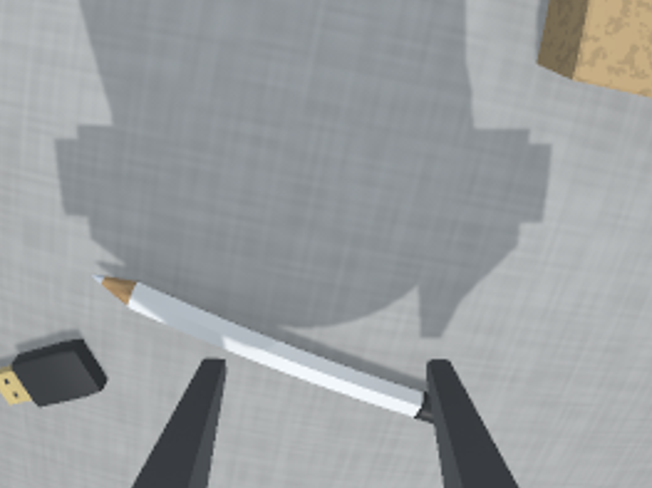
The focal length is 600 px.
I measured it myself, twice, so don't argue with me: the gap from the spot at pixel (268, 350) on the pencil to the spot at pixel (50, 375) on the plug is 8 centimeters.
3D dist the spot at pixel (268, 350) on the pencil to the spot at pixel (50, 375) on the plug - 8 centimeters.
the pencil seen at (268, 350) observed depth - 19 centimeters.
